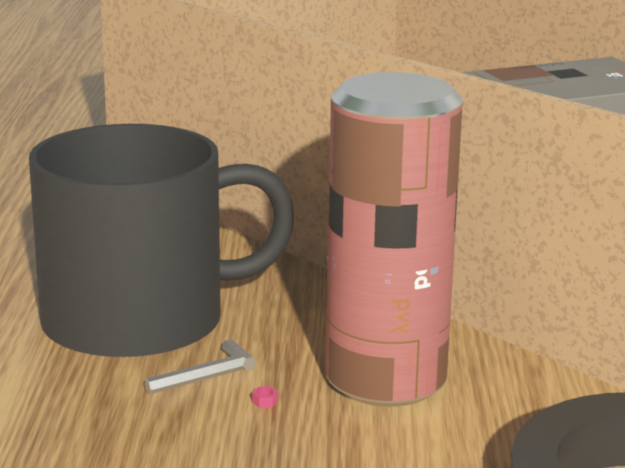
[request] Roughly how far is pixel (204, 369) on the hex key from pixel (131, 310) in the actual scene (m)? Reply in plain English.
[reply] The segment joining pixel (204, 369) on the hex key and pixel (131, 310) has a length of 0.044 meters.
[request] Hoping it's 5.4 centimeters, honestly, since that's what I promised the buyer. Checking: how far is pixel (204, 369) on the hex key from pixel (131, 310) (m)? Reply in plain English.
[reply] The direct distance between pixel (204, 369) on the hex key and pixel (131, 310) works out to 0.044 meters.
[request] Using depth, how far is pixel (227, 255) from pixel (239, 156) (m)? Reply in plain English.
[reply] A string stretched from pixel (227, 255) to pixel (239, 156) would measure 0.055 meters.
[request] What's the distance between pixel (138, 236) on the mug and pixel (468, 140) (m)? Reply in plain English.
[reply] Between pixel (138, 236) on the mug and pixel (468, 140), the distance is 0.155 meters.
